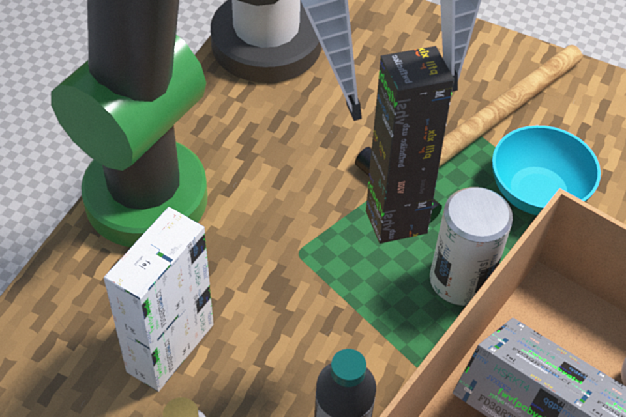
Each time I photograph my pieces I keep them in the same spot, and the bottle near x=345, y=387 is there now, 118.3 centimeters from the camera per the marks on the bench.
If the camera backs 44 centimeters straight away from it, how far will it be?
162.3 centimeters
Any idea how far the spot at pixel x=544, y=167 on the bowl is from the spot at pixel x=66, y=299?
about 73.3 centimeters
